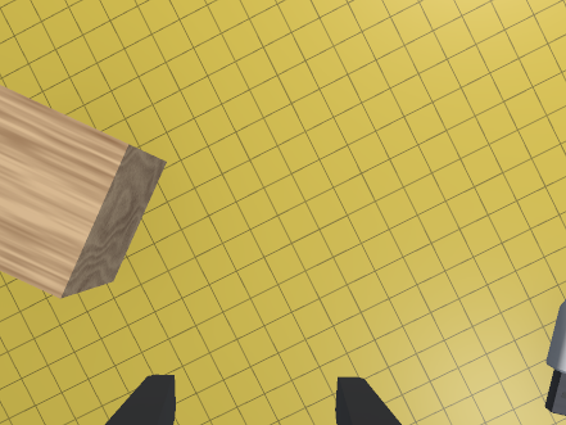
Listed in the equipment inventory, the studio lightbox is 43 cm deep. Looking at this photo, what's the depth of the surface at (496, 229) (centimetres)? about 17.3 cm
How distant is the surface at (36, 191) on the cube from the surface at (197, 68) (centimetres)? about 6.3 cm
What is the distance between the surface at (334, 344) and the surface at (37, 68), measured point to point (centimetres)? about 12.1 cm
